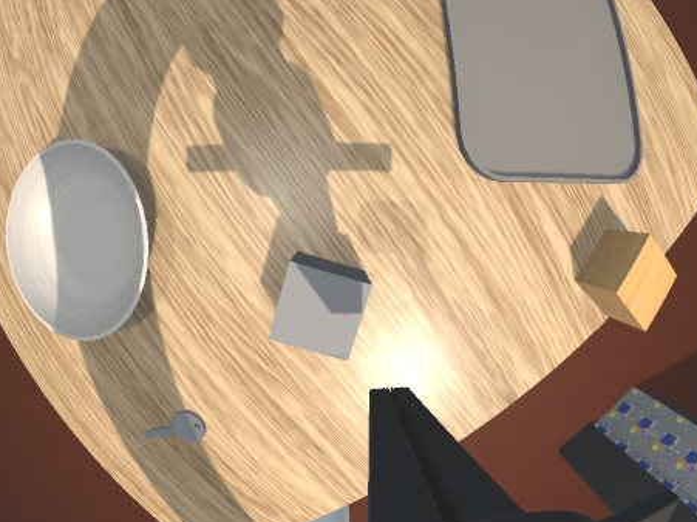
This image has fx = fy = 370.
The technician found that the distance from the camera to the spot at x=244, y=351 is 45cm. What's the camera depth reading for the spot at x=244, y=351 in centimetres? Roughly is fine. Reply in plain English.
The camera is separated from the spot at x=244, y=351 by 45cm.
